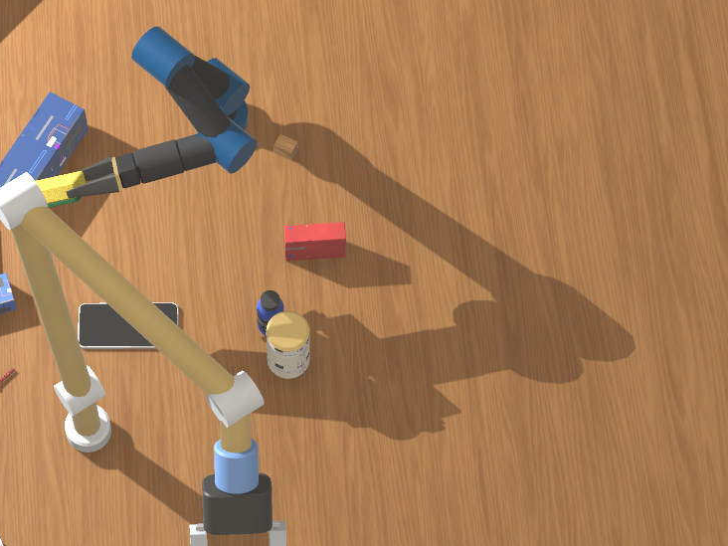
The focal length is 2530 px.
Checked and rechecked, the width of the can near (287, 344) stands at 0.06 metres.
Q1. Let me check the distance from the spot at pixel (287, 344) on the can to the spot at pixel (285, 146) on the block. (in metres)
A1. 0.37

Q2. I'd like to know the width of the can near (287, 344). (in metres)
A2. 0.06

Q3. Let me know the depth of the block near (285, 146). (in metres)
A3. 3.86

